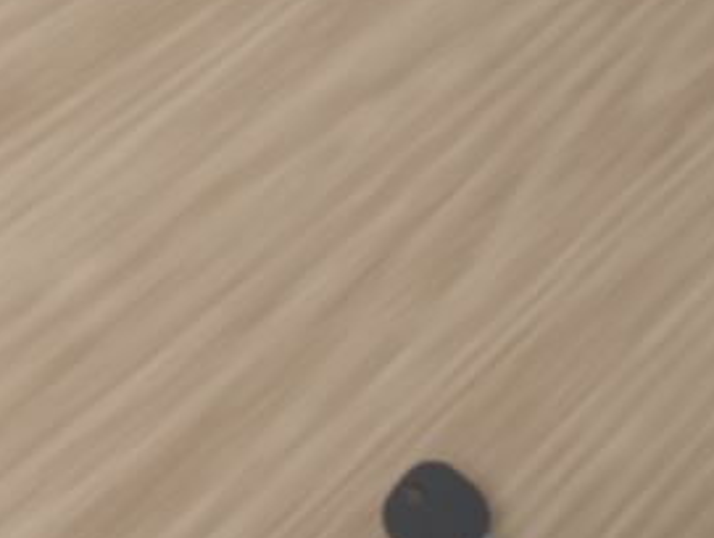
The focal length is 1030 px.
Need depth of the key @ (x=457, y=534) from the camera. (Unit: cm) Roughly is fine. Looks like 21 centimeters.
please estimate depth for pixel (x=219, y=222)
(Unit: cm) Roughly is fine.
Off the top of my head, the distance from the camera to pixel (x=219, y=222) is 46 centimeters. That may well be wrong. Maybe 23 centimeters.
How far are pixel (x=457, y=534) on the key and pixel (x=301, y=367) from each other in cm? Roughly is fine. Close to 5 centimeters.
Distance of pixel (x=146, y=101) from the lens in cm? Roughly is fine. Estimated at 24 centimeters.
